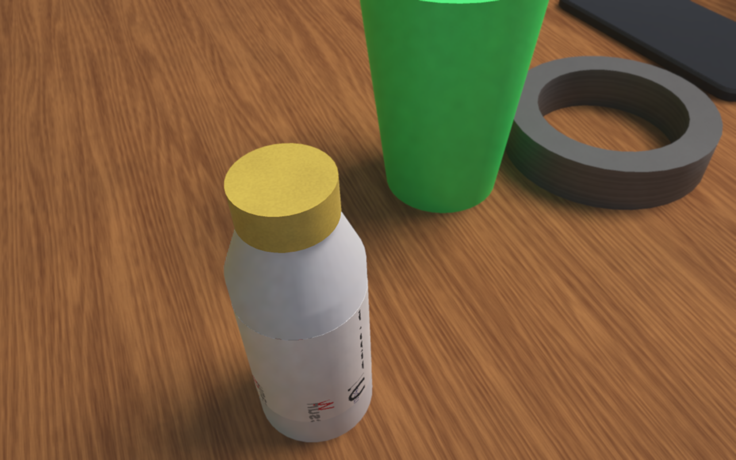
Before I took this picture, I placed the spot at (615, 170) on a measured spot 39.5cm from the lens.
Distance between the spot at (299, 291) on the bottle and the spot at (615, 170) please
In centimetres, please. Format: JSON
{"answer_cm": 25.4}
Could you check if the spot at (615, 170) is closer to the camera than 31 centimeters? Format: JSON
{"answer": false}
